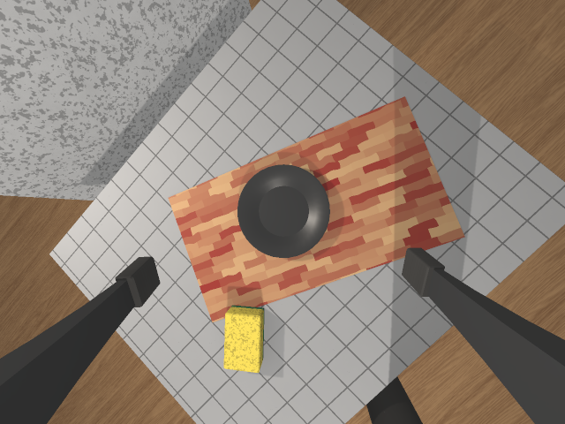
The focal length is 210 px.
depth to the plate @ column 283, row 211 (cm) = 38.8
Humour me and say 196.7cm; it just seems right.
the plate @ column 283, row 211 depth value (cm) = 38.8
